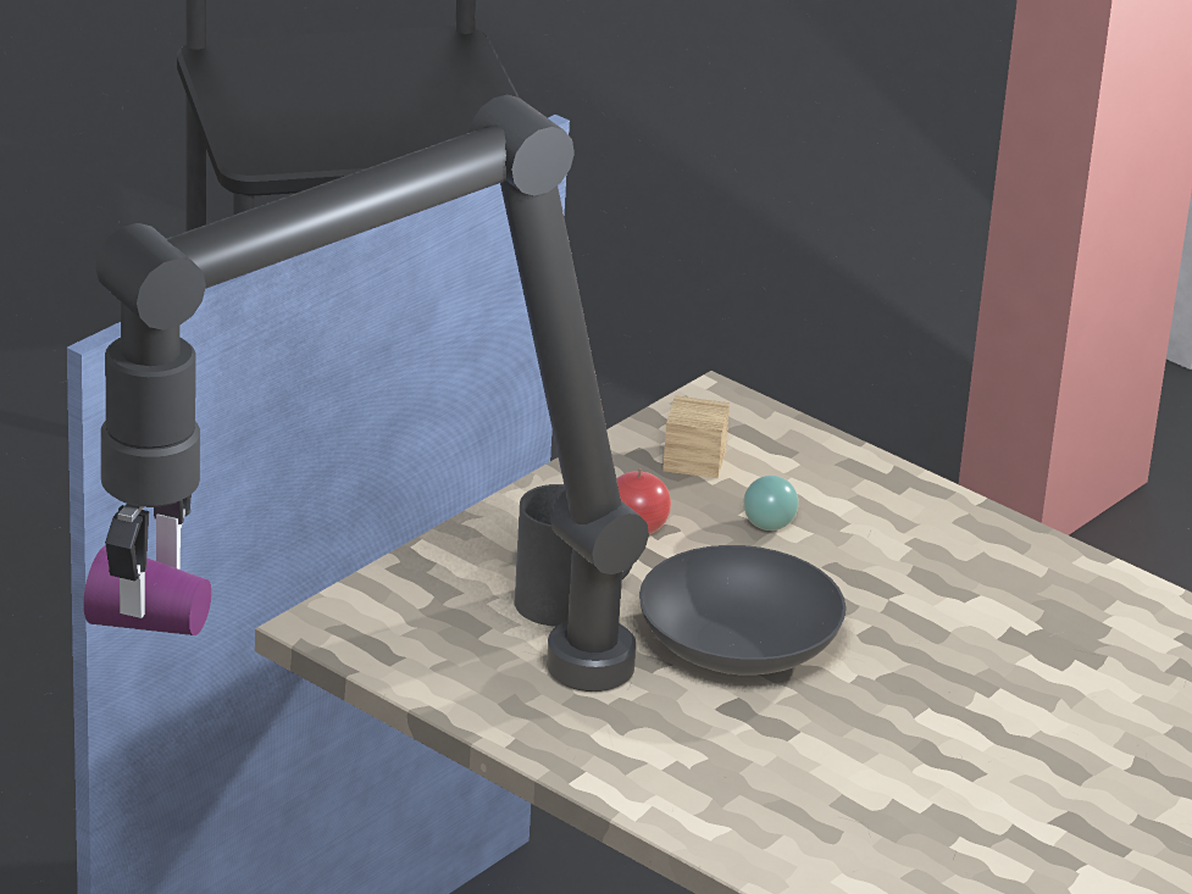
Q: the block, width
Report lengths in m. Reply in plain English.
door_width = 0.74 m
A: Approximately 0.06 m.
